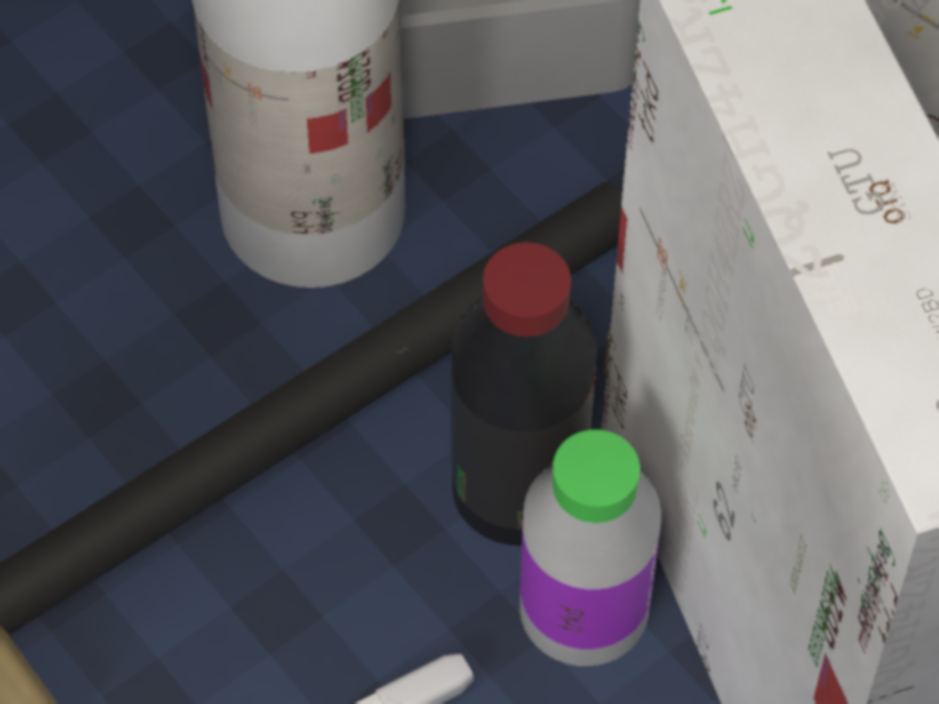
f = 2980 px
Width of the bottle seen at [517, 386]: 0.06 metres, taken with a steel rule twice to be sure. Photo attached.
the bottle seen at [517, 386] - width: 0.06 metres
